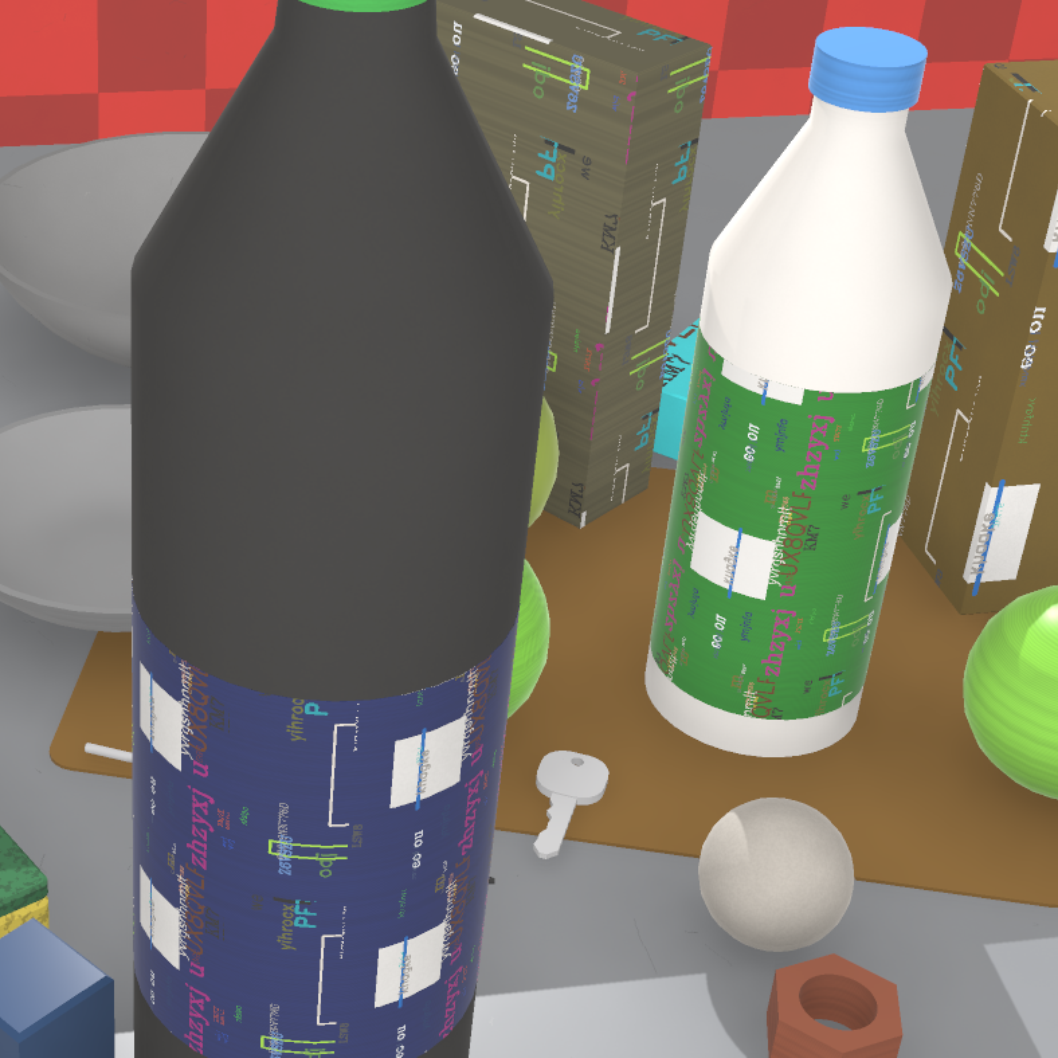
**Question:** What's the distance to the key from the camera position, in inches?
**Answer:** 26.8

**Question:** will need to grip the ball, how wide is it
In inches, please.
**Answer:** 1.6

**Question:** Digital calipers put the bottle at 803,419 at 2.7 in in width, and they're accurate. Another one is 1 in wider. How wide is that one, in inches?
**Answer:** 3.7

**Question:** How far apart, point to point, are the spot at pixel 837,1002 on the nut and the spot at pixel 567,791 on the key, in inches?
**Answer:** 4.4

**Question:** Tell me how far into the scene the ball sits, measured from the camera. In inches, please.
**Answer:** 24.2

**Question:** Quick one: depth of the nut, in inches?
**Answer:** 24.2

